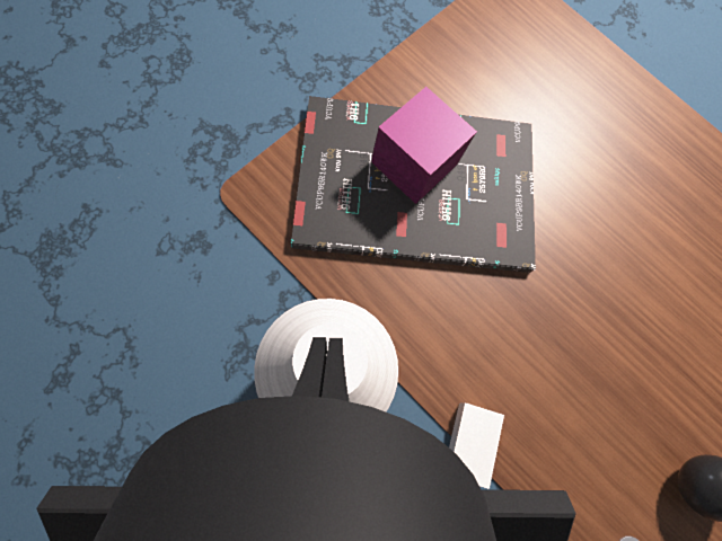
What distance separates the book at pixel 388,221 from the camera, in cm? 35.6cm
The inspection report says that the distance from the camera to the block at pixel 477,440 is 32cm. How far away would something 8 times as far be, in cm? 256cm
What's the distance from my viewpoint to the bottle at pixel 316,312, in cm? 23.7cm
